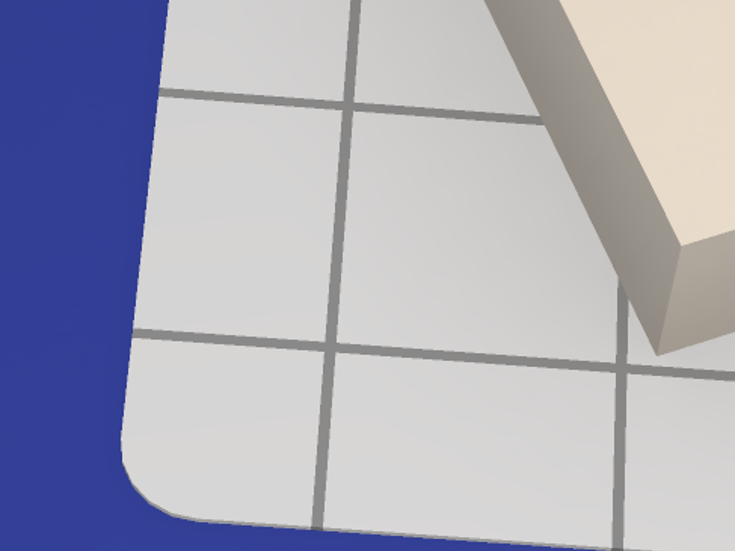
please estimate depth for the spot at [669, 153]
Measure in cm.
48.4
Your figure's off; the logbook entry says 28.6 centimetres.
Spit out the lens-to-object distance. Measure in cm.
28.6
